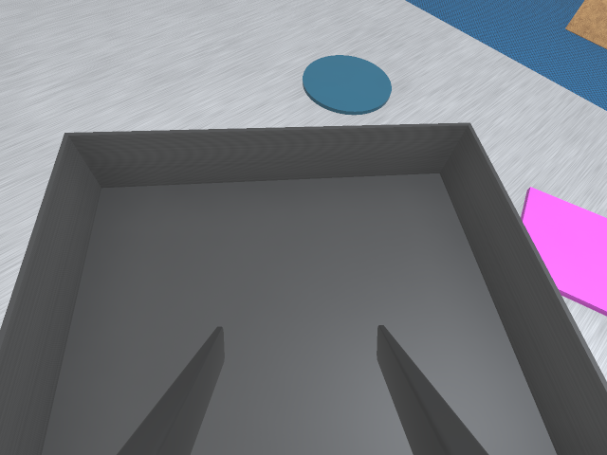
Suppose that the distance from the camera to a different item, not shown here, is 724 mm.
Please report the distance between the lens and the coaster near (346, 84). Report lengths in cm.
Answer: approximately 35.7 cm
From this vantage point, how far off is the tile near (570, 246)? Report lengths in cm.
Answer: approximately 27.1 cm
